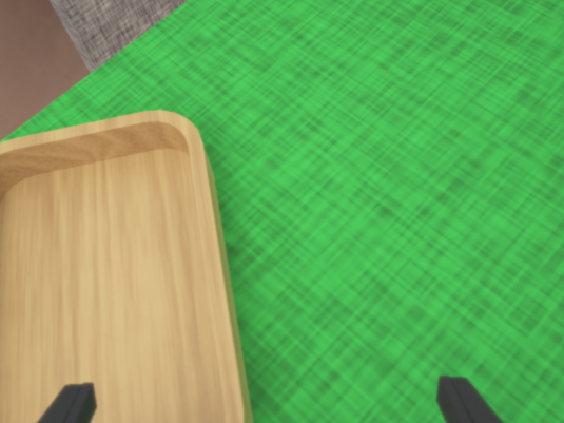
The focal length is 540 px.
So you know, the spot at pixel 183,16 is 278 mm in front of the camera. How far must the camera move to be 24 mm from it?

That would be 254 mm.

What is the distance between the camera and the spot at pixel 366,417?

The spot at pixel 366,417 has a depth from the camera of 180 mm.

